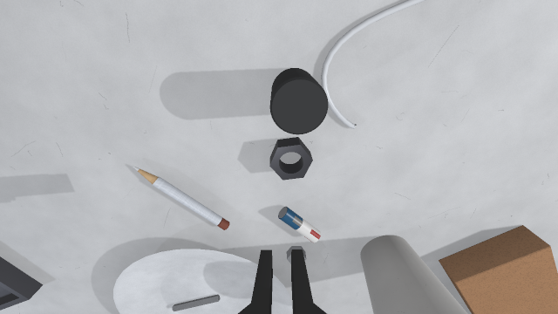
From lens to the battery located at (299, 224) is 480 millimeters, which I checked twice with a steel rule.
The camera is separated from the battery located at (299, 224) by 480 millimeters.
